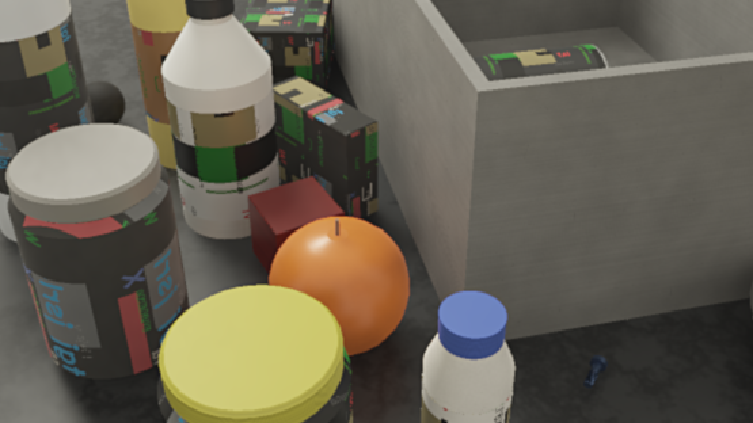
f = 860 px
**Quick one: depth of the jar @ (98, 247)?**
approximately 42.8 centimetres

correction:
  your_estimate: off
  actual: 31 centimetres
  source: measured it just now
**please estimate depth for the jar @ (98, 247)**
31 centimetres

